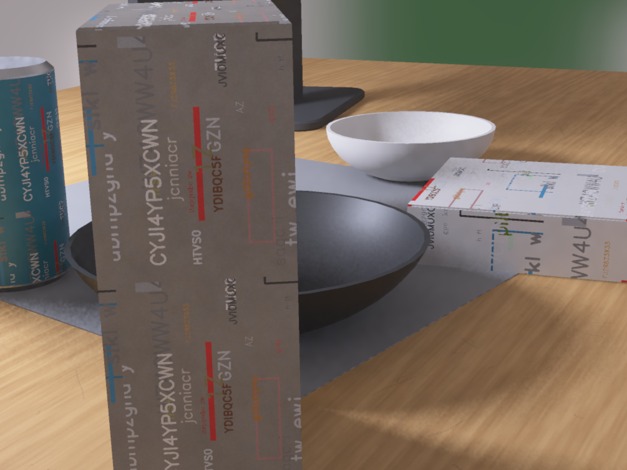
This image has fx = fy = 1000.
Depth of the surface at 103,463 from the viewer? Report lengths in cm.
37.2

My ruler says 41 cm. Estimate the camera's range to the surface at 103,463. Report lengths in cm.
41

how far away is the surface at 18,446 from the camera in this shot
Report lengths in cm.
42.5

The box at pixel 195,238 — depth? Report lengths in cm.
32.8

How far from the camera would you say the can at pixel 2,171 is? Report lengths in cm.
58

